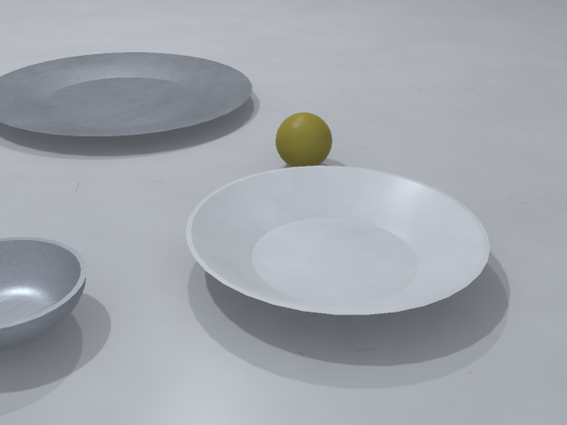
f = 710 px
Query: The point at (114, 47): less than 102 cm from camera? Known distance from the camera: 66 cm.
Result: yes
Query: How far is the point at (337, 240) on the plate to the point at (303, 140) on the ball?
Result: 8.2 cm
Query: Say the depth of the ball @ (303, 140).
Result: 40.2 cm
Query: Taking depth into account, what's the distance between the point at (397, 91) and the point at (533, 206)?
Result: 20.2 cm
